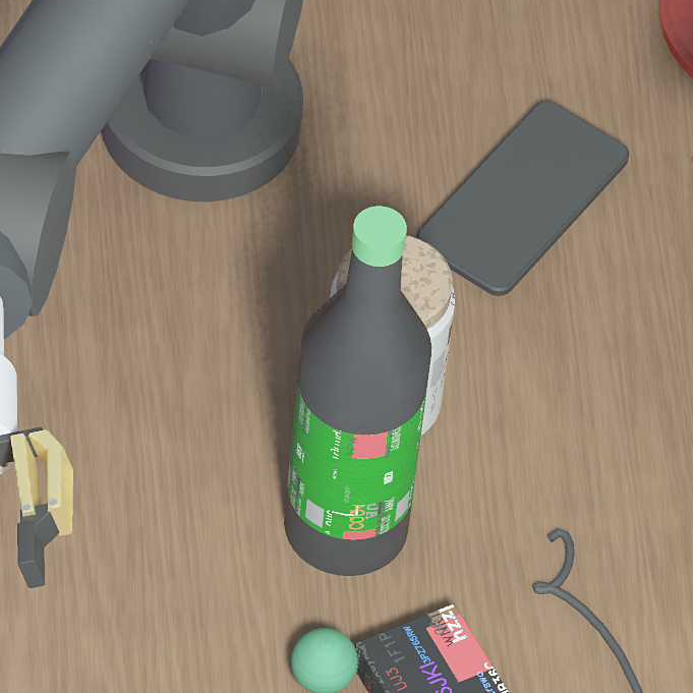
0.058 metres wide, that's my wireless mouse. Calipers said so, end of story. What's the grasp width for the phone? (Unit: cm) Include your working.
Distance ≈ 340.5 cm
Endpoints: (484, 159), (564, 232)
Apparent size = √((564 − 484)² + (232 − 159)²) = 108 px
Focal length ≈ 5350 px
True size = distance × apparent size / focal length = 340.5 × 108 / 5350 = 6.9 cm
